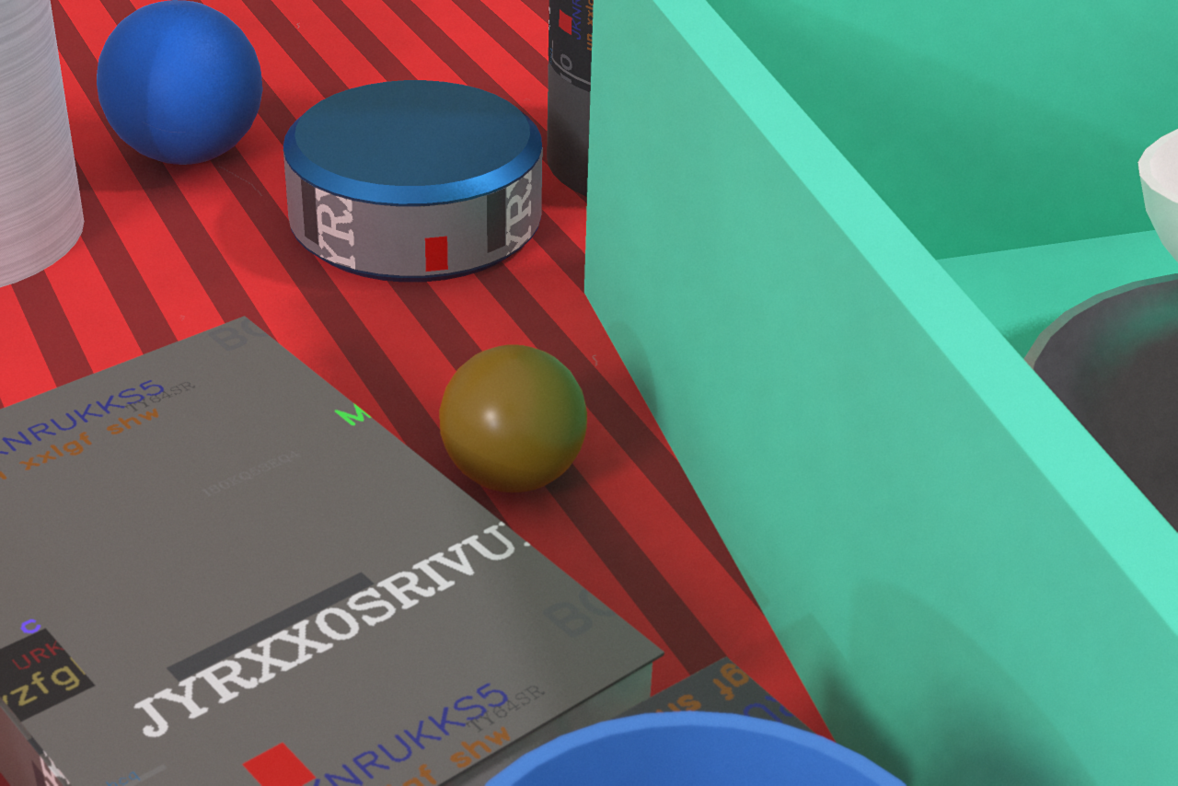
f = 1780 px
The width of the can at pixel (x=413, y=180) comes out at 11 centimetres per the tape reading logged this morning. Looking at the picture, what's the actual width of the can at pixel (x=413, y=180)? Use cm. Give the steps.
True size ≈ 11.0 cm, as given
There's nothing to calculate: the width is 11.0 cm.
